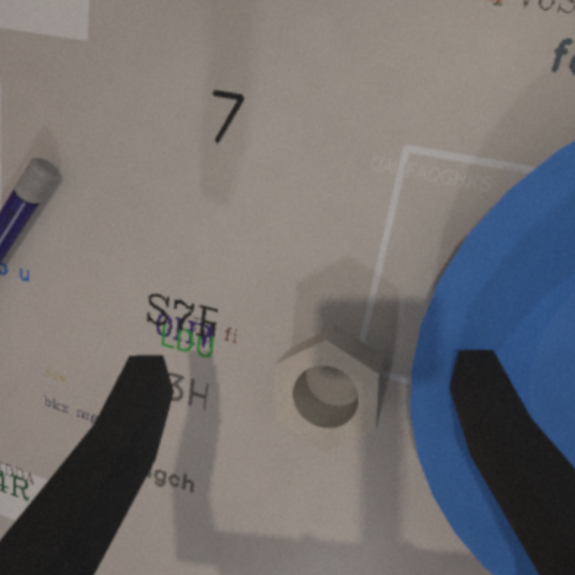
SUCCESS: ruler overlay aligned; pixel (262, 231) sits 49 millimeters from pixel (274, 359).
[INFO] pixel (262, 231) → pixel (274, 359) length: 49 millimeters
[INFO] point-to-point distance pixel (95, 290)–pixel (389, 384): 126 millimeters
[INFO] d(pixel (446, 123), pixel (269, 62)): 62 millimeters
